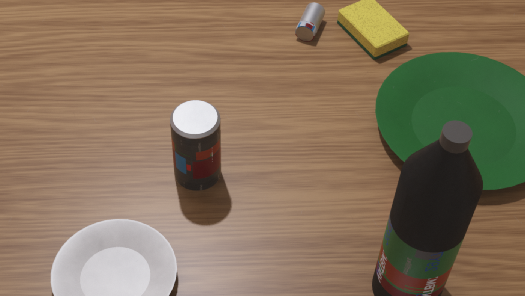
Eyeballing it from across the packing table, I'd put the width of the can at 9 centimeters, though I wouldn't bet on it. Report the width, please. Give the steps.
Depth: about 110.4 cm
Edges: (172, 146), (220, 145)
Size in the image = sqrt((220 - 172)^2 + (146 - 145)^2) = 48 px
Focal length: about 830 px
Actual size = depth * size in the image / focal length = 110.4 * 48 / 830 = 6.4 cm
